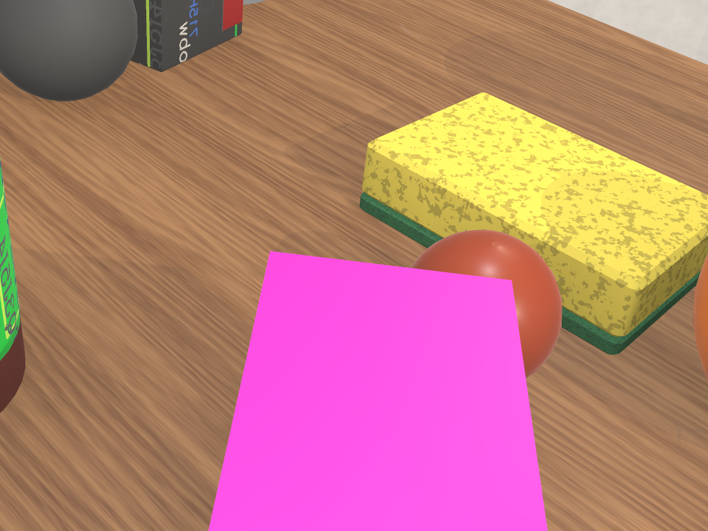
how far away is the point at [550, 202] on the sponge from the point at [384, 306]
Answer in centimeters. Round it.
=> They're about 13 centimeters apart.
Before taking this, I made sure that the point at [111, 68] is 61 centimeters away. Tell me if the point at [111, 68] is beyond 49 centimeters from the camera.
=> yes
